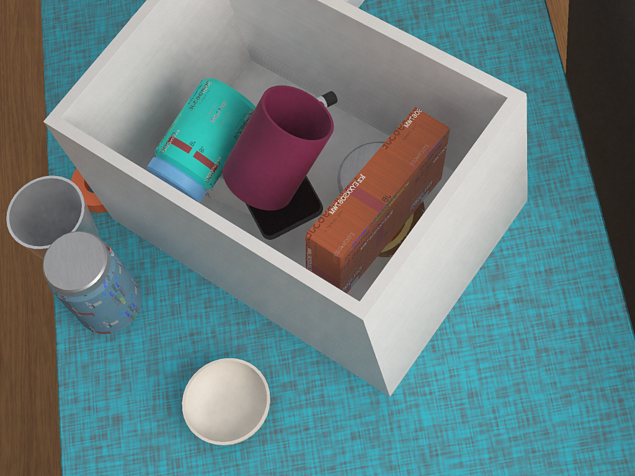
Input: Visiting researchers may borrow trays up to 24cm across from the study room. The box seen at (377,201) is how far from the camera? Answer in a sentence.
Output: Relative to the camera, the box seen at (377,201) sits at a depth of 112.3cm.
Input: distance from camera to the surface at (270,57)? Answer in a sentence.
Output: The depth at the surface at (270,57) is 139.6cm.
